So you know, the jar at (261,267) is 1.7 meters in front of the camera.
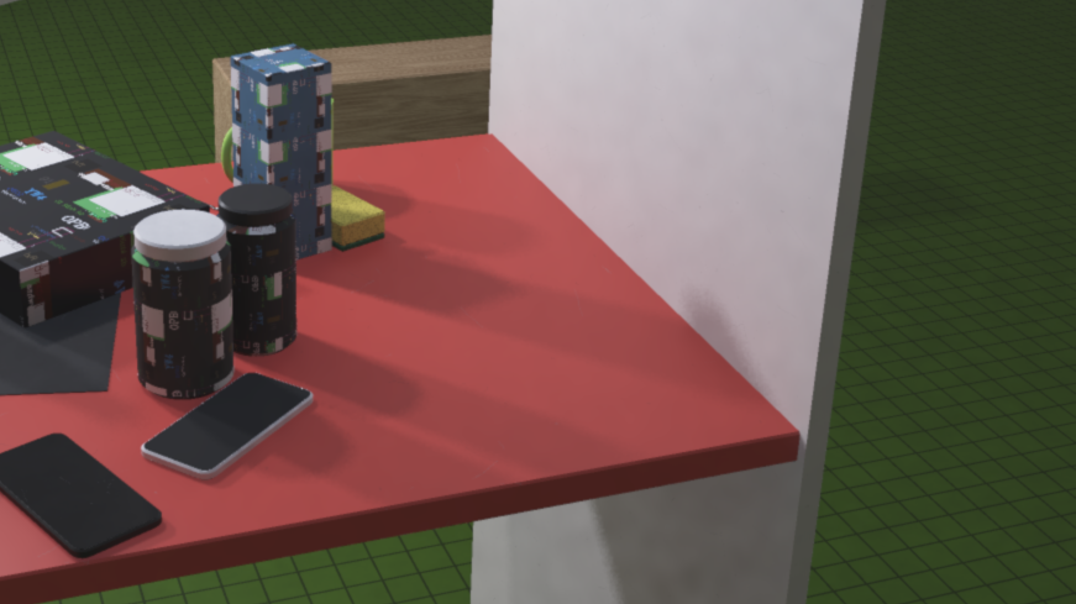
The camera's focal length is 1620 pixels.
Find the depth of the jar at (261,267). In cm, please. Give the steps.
Distance = 170.0 cm, as given
No estimate is needed, so the answer is 170.0 cm.
